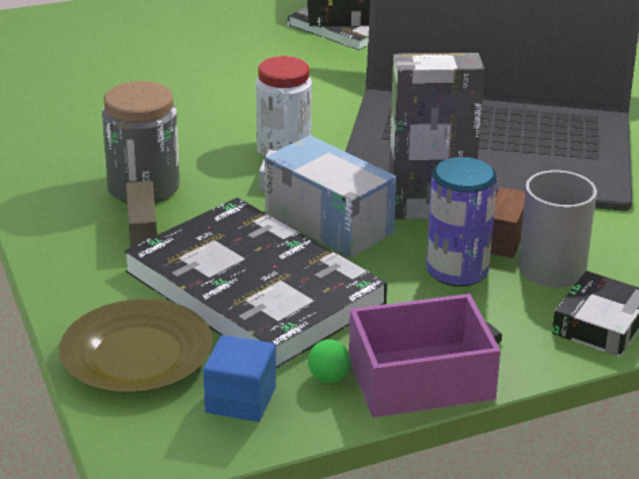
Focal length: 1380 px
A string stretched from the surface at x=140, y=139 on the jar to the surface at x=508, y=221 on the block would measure 0.41 m.
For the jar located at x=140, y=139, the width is 0.08 m.
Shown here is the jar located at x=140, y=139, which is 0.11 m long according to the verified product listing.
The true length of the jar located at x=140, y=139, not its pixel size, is 0.11 m.
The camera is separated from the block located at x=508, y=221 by 1.45 m.
